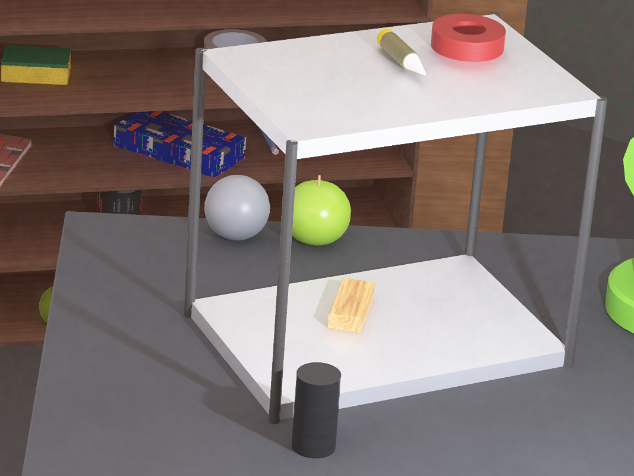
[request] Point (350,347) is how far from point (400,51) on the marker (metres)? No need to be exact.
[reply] 0.3 m
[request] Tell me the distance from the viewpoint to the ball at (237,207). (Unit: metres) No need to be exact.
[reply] 2.5 m
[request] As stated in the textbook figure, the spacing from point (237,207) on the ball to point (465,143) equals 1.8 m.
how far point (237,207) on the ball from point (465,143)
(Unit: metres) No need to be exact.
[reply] 1.8 m
